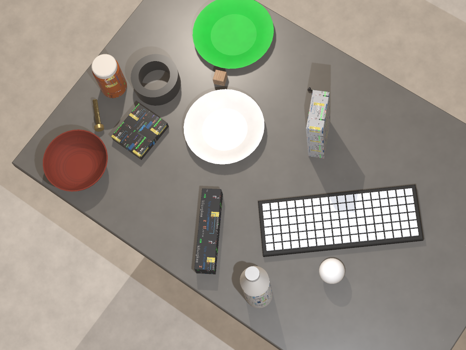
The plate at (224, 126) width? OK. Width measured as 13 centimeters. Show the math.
Real span = 13.0 cm, as given
No estimate is needed, so the answer is 13.0 cm.
